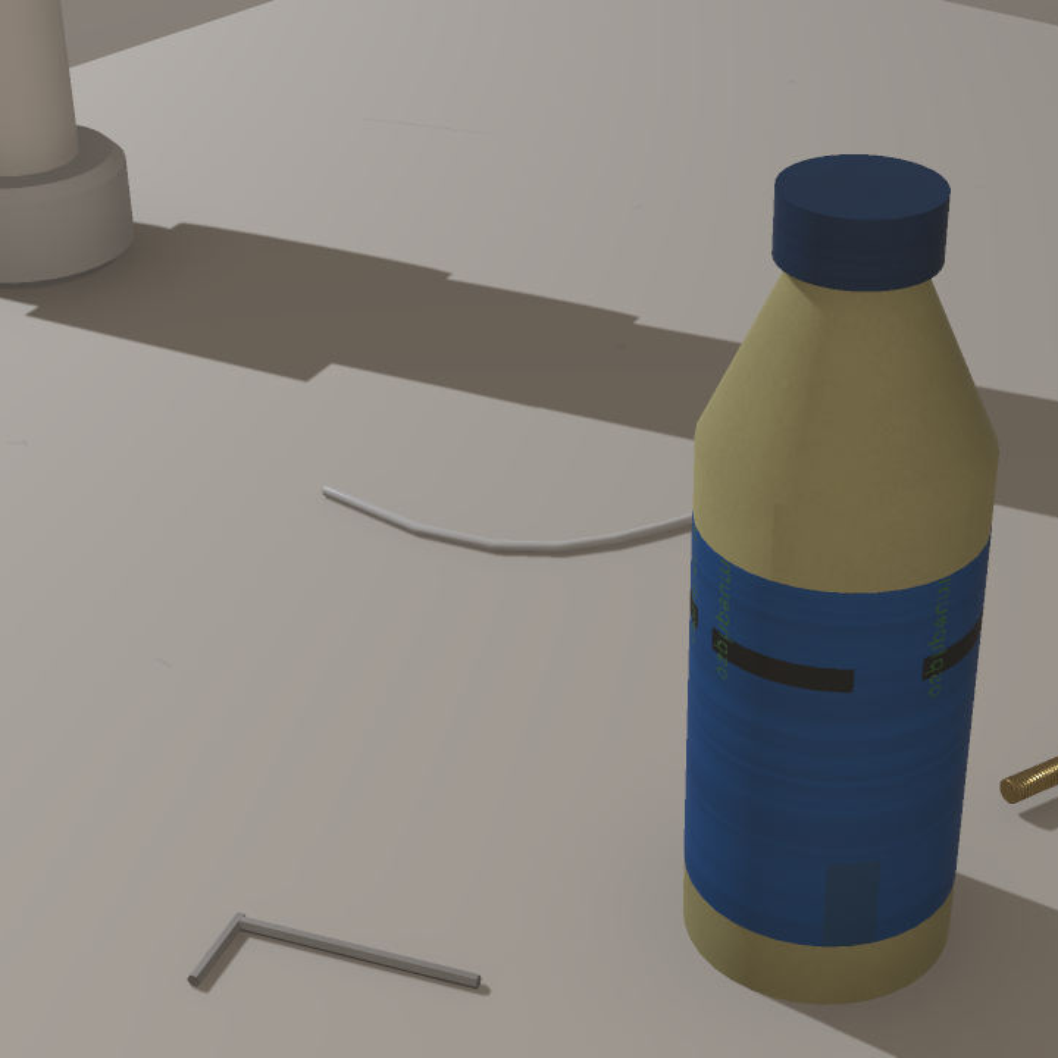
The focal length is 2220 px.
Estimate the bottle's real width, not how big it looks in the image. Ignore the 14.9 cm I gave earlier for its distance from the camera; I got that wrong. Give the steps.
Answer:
Depth ~ 40.8 cm
Endpoints: (691, 564), (984, 593)
Apparent size = sqrt((984 - 691)**2 + (593 - 564)**2) = 294 px
Real size = depth * apparent size / focal length = 40.8 * 294 / 2220 = 5.4 cm
